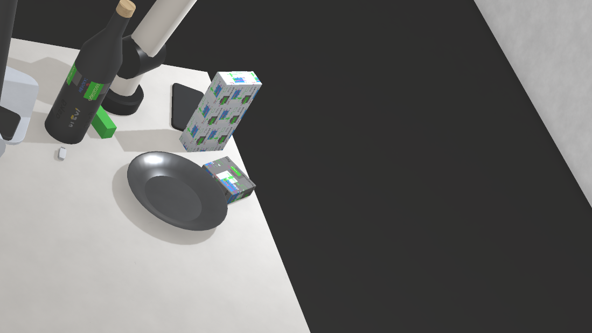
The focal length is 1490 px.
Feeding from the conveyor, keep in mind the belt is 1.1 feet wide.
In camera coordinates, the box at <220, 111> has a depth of 9.2 feet.
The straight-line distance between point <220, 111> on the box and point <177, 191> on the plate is 0.6 feet.
